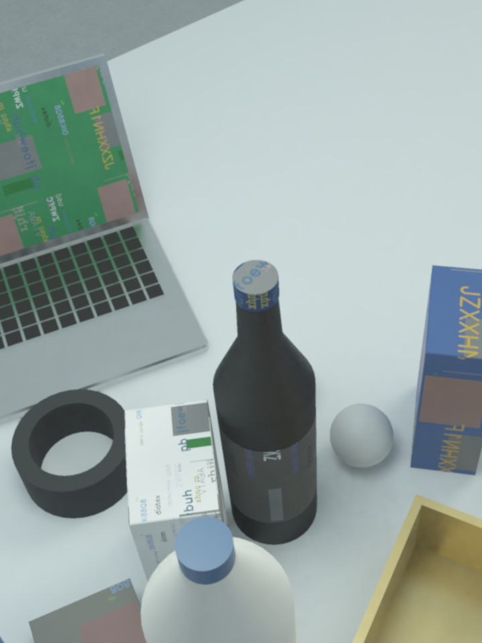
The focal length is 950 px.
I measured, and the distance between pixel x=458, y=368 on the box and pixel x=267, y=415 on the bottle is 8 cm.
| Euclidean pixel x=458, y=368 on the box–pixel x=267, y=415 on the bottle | 8 cm |
